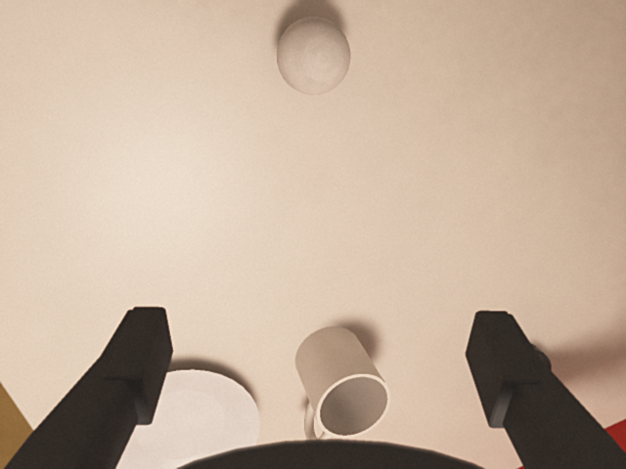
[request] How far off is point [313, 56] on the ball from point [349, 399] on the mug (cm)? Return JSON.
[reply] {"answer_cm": 33.6}
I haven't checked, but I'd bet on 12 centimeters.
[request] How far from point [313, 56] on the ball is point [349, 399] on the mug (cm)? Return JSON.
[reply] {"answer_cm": 33.6}
